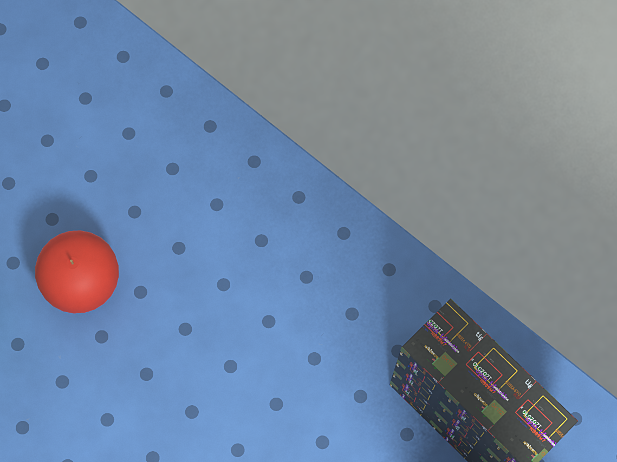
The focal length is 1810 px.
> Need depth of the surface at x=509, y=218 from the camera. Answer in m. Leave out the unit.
2.57
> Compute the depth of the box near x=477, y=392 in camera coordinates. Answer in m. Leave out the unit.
1.59
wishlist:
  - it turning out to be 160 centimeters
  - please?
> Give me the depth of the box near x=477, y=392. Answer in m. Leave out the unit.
1.59
